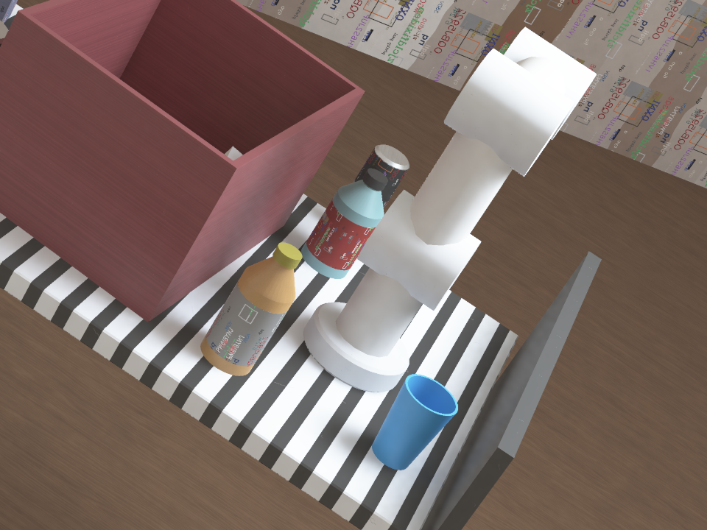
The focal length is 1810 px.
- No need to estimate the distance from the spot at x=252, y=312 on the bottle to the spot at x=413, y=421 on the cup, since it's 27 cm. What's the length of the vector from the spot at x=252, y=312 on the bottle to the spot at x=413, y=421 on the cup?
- 27 cm
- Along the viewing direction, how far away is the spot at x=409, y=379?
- 256 cm
